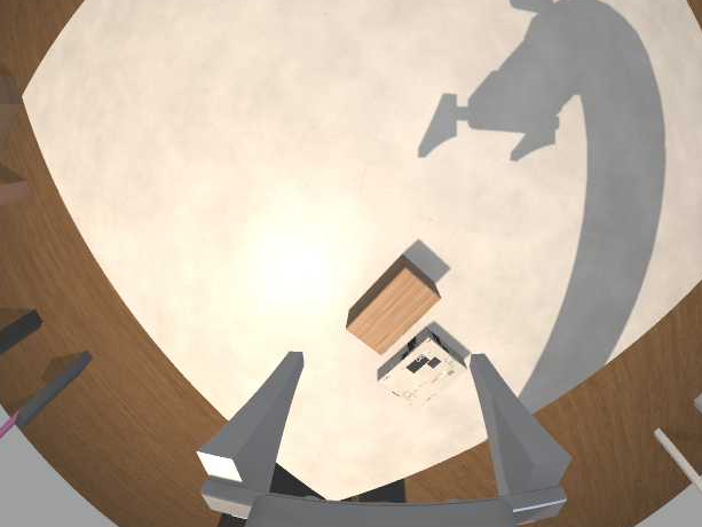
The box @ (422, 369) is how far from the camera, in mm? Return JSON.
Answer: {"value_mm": 369}
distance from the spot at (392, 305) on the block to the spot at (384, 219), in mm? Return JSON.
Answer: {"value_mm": 91}
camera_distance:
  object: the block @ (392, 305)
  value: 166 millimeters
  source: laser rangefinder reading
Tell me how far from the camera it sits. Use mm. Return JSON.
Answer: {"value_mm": 166}
